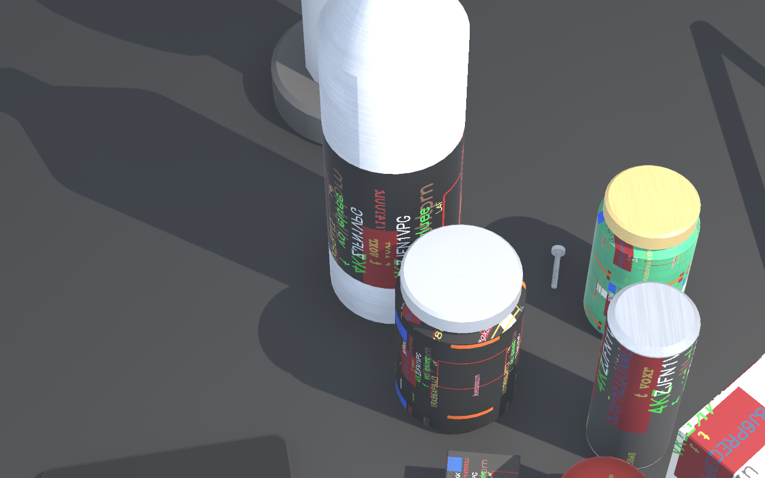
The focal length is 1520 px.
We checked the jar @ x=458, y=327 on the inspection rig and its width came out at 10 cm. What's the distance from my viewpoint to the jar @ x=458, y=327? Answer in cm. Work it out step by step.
True size ≈ 10.0 cm, as given
Edge pixels: (395, 328), (522, 328)
Apparent size = 522 − 395 = 127 px
Depth = focal length × true size ÷ apparent size = 1520 × 10.0 ÷ 127 = 119.7 cm
